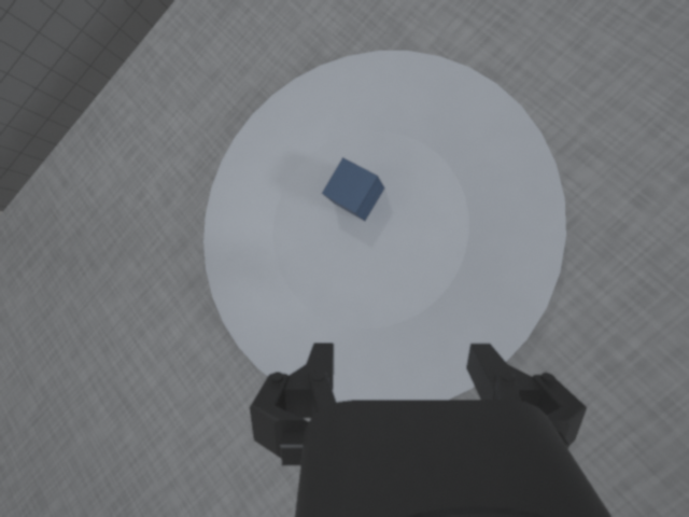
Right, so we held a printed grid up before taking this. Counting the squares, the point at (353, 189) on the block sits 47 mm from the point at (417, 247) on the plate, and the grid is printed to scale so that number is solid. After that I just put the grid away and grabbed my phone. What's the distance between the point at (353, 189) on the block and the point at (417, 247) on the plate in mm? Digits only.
47
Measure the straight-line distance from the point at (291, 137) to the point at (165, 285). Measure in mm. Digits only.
131
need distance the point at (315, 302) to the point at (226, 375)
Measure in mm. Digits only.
76
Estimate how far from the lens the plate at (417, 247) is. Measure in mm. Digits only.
196
